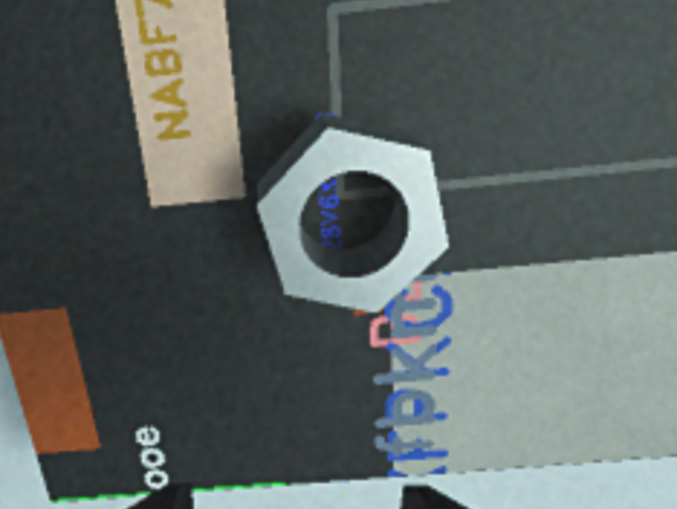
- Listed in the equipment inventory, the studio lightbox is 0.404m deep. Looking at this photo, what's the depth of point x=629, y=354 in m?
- It's roughly 0.172m from the lens.
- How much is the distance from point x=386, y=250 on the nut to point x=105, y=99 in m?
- I get 0.062m.
